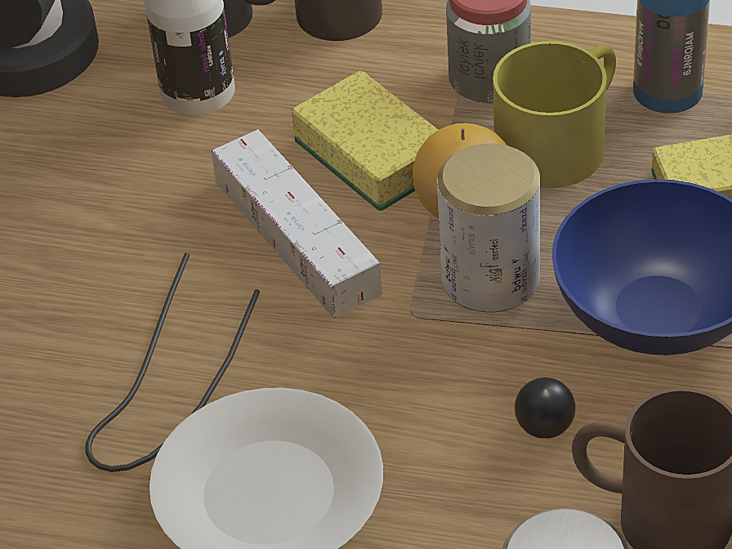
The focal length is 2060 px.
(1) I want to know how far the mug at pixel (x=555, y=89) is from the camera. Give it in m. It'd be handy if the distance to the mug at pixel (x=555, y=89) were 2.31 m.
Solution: Approximately 1.66 m
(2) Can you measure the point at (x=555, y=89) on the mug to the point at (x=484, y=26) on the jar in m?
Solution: Approximately 0.08 m
